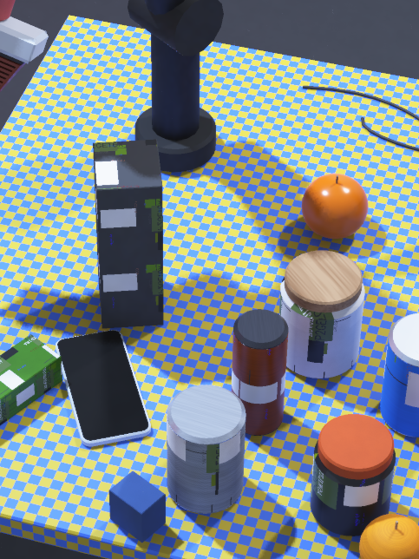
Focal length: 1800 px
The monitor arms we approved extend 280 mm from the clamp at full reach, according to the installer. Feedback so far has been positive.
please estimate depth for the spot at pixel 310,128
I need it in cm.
215cm.

